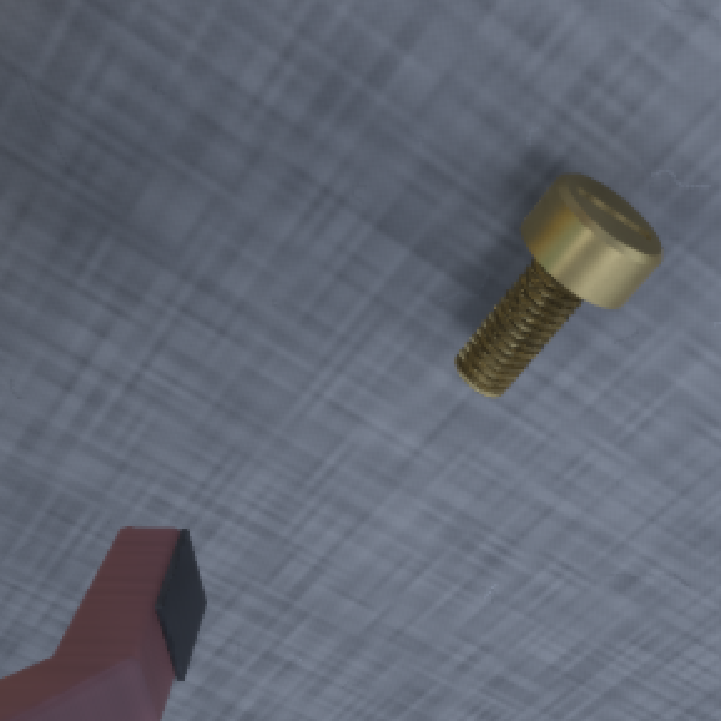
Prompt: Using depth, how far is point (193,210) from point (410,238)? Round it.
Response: 0.04 m

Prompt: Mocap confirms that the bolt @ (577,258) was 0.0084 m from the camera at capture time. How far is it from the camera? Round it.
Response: That 0.0084 m doesn't fit this picture. I'd estimate 0.16 m.

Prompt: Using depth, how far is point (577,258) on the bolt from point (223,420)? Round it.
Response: 0.09 m

